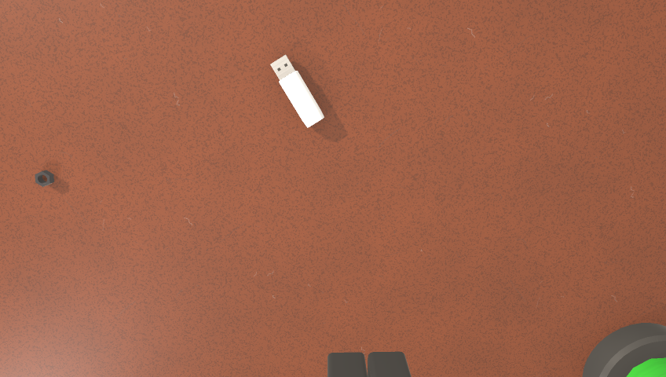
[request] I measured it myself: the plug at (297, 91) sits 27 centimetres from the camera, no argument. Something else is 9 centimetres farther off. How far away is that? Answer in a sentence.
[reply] That comes to 36 centimetres.
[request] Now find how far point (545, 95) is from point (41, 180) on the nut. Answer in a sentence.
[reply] Going straight from point (41, 180) on the nut to point (545, 95) covers 35.5 centimetres.
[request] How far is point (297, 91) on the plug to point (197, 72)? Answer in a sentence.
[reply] A straight line from point (297, 91) on the plug to point (197, 72) would be 6.8 centimetres long.
